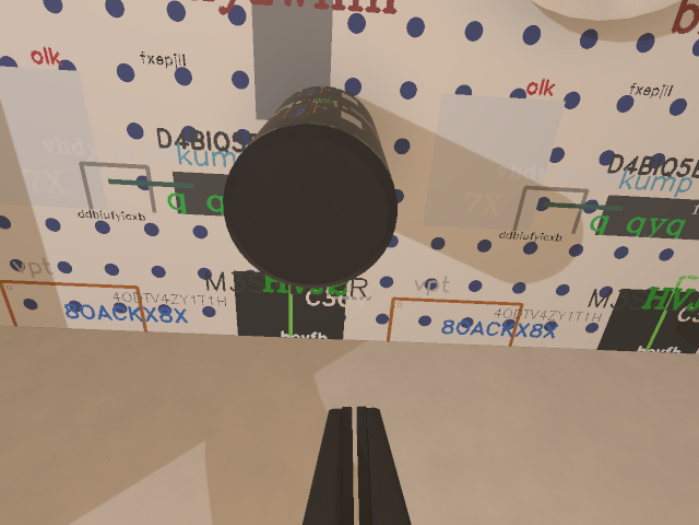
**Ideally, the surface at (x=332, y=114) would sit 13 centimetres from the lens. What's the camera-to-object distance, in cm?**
Looks like 17 centimetres.

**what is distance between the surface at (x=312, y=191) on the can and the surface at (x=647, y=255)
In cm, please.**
Around 27 centimetres.

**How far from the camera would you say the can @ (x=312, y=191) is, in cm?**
I'd say 16 centimetres.

